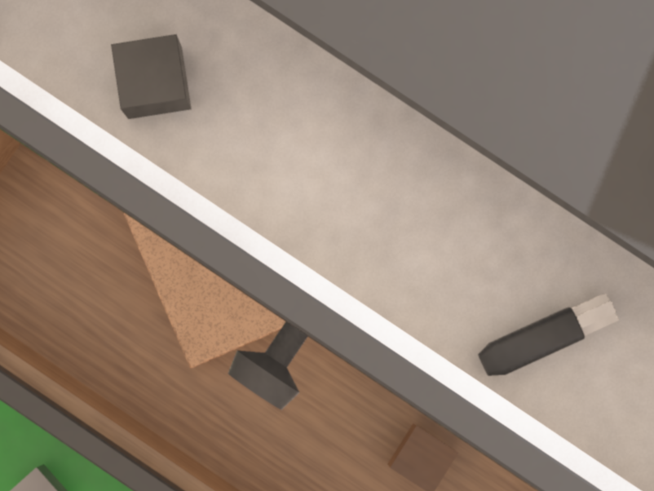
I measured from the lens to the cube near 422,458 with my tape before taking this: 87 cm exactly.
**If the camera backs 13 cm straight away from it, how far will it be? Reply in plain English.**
It works out to 100 cm.

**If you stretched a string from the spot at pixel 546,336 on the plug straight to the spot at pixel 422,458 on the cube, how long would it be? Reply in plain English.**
The vector from the spot at pixel 546,336 on the plug to the spot at pixel 422,458 on the cube has a length of 22.6 cm.

